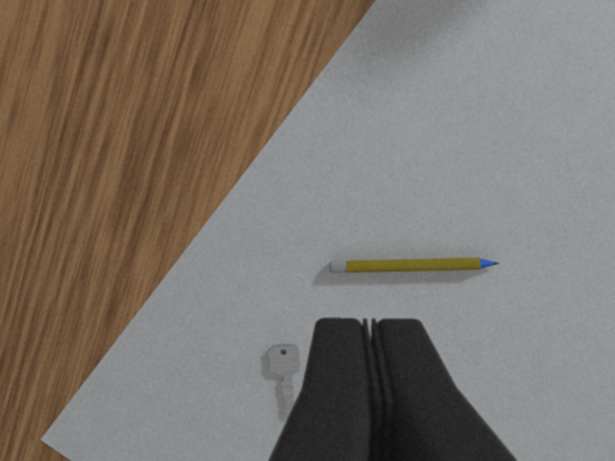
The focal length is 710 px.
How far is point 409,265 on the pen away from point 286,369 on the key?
105 mm
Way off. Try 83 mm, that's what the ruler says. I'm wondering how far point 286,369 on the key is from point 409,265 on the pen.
83 mm
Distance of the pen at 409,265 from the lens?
344 mm
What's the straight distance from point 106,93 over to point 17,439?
193 mm
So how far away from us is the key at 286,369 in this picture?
362 mm
